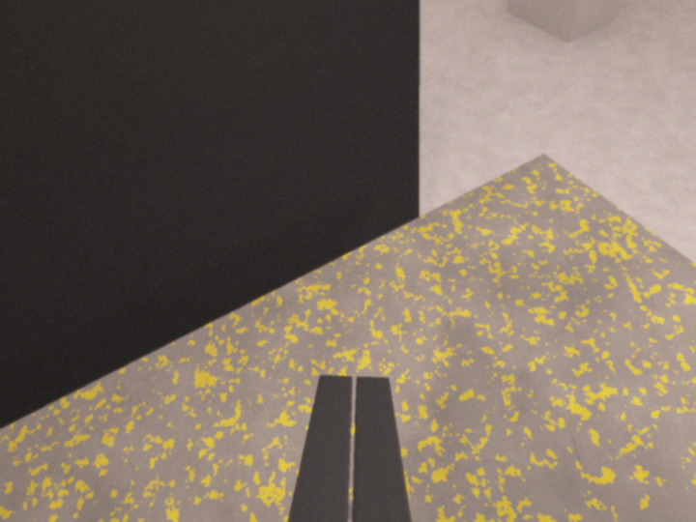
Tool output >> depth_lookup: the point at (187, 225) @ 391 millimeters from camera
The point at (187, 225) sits 391 millimeters from the camera.
